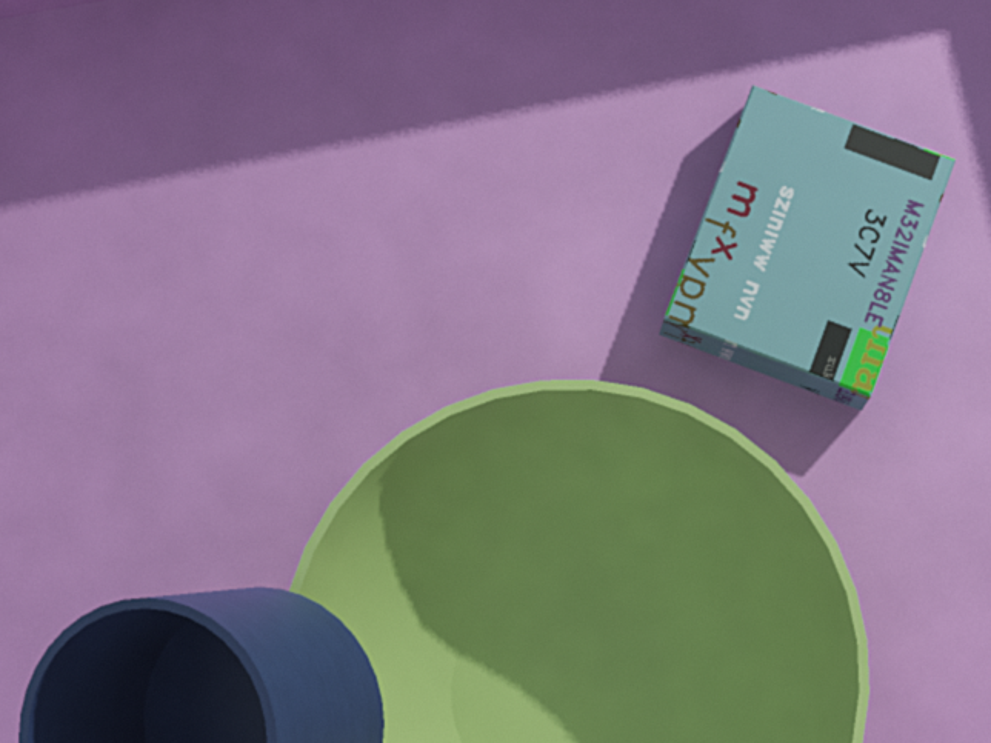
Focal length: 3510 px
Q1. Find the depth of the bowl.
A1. Estimated at 1129 mm.

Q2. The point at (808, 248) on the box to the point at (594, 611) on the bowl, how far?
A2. ~137 mm

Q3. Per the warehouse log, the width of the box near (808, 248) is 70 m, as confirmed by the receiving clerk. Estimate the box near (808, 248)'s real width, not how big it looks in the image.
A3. Roughly 70 mm. The 70 m figure must have the wrong number or unit.

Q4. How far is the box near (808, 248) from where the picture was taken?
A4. The camera is 1140 mm from the box near (808, 248).

